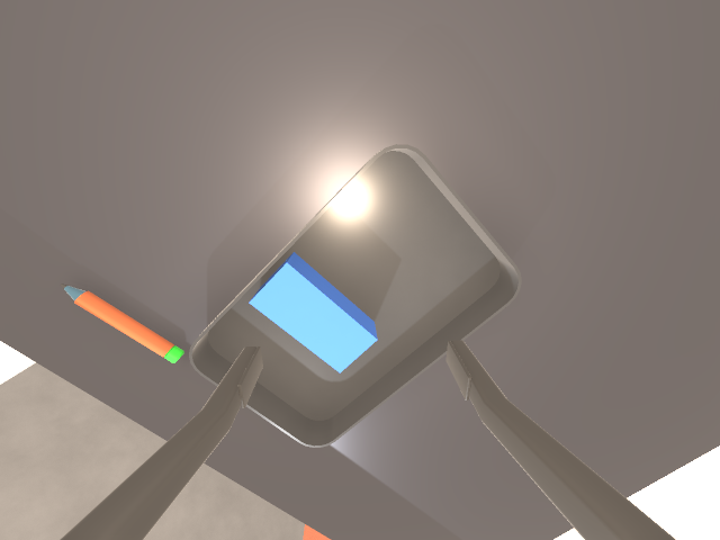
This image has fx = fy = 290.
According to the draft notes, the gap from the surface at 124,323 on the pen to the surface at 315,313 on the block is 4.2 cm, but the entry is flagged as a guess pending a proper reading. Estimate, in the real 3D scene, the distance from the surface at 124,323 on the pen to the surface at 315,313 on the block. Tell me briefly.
About 14.2 cm.
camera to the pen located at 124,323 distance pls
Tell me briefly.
Close to 21 cm.
